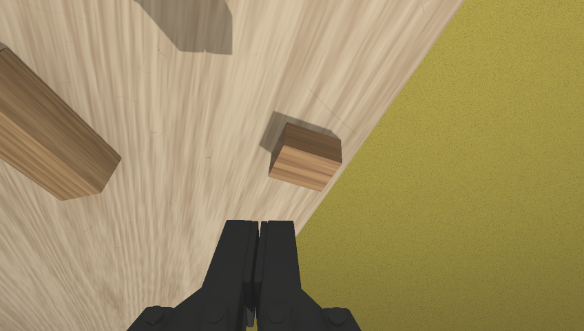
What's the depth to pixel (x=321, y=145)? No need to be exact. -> Around 19 centimetres.
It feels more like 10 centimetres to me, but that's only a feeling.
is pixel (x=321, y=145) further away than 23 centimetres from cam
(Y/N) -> N.
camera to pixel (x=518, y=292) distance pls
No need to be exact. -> Around 218 centimetres.
